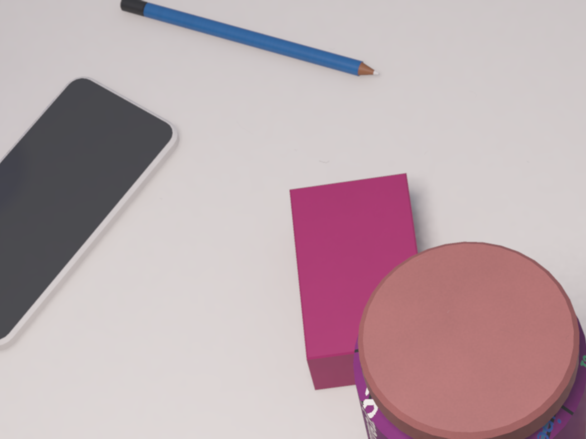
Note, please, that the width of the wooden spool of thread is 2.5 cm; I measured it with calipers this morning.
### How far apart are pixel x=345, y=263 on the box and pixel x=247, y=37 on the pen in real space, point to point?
15.6 cm

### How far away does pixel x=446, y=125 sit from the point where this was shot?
85.9 cm

